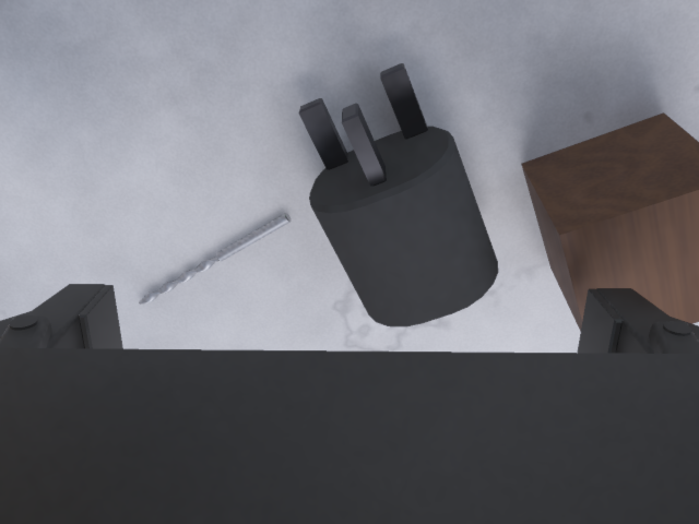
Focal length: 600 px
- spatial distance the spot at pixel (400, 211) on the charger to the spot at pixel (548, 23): 0.06m
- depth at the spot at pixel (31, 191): 0.17m
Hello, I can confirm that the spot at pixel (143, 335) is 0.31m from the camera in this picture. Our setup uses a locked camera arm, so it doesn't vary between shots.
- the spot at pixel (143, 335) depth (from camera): 0.31m
